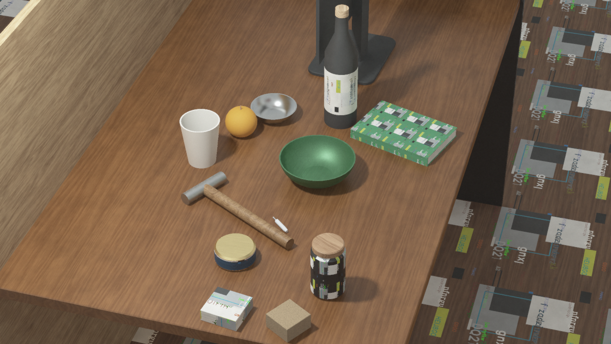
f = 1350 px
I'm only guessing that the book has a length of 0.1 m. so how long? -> 0.2 m
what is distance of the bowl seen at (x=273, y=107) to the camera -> 3.2 m
